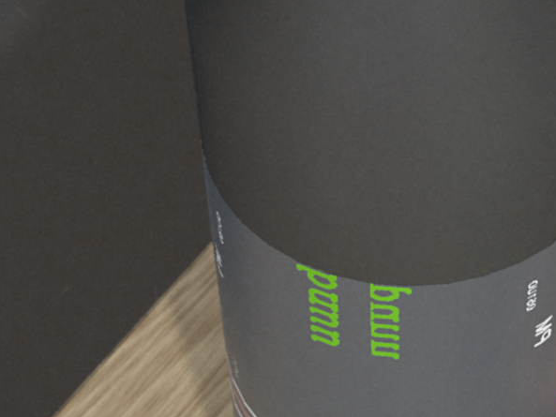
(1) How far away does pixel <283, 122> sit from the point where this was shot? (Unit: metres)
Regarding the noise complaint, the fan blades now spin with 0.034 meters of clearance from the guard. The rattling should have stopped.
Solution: around 0.314m
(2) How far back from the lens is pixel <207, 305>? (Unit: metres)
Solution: around 0.523m
